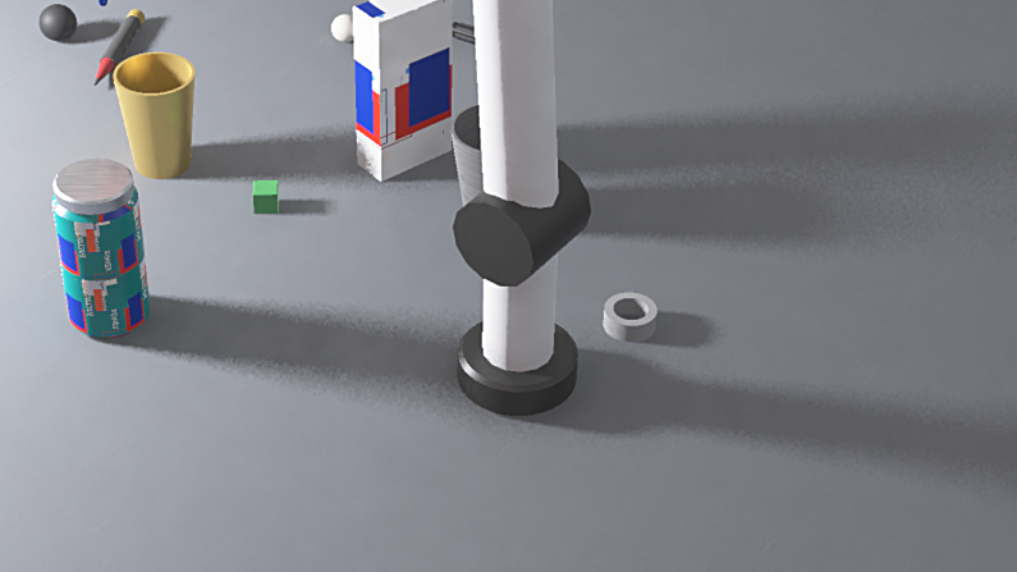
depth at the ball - 2.2 meters.
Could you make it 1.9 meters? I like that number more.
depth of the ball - 2.2 meters.
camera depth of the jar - 1.8 meters.
